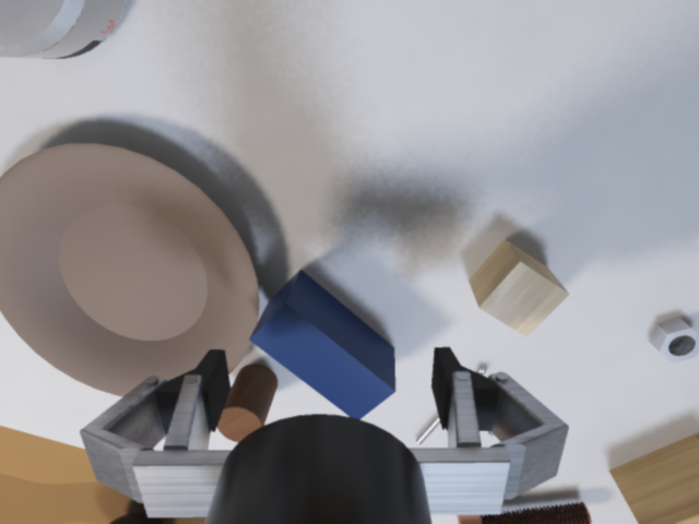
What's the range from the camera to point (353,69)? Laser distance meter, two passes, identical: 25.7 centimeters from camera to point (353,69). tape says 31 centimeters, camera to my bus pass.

25.7 centimeters.

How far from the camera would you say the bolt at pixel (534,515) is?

37 centimeters.

